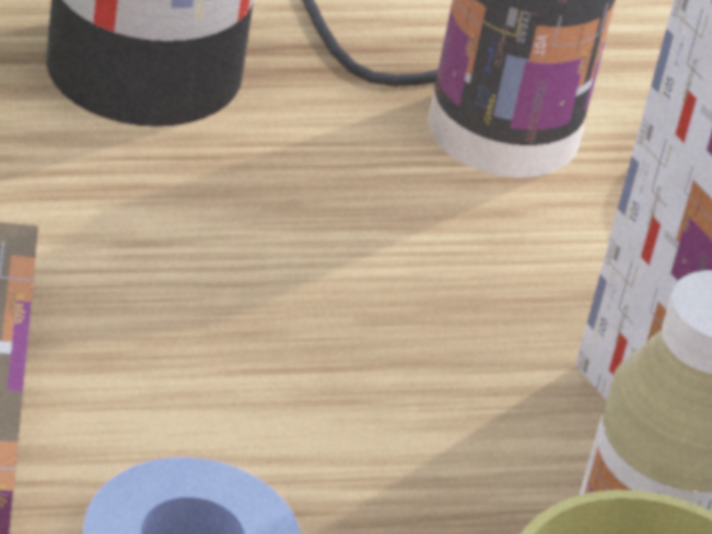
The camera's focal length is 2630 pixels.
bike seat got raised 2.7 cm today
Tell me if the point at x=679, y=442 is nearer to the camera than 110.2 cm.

yes

